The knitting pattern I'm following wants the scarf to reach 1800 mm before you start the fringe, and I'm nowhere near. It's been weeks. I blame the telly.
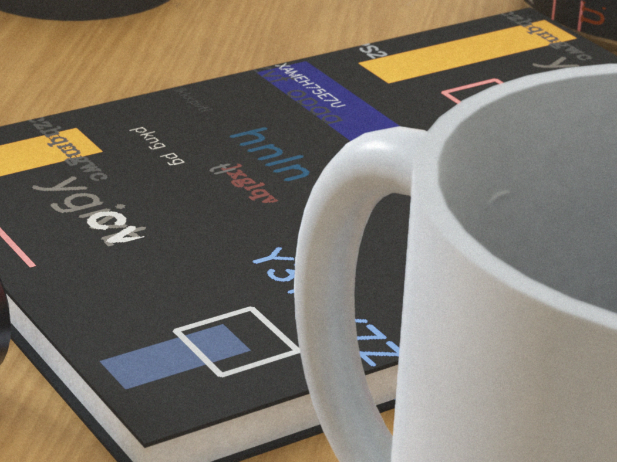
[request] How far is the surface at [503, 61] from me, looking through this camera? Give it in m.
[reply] 0.481
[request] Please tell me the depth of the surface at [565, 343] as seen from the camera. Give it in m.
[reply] 0.205
